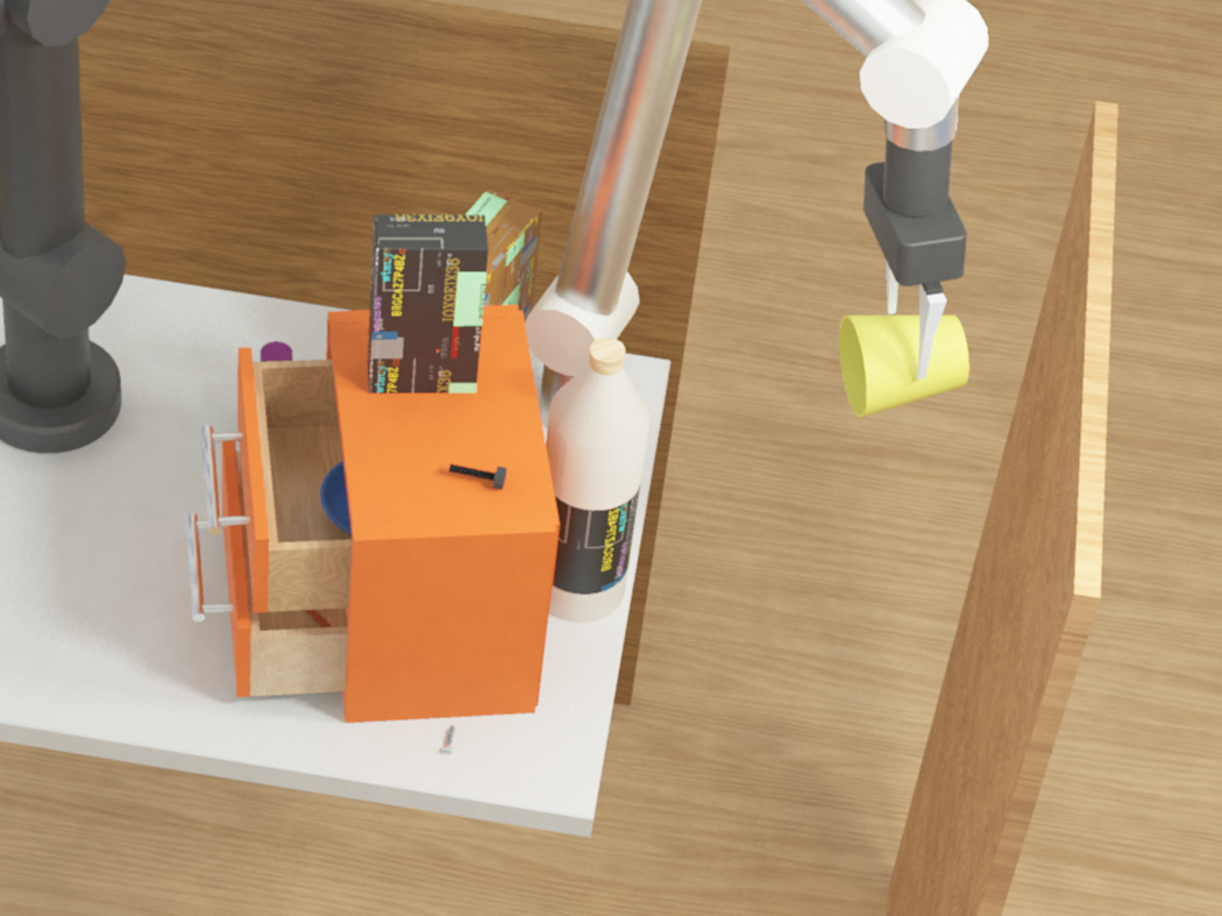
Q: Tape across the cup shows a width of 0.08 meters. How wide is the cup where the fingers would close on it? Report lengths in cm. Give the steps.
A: Real size ~ 8.0 cm, as given
No estimate is needed, so the answer is 8.0 cm.
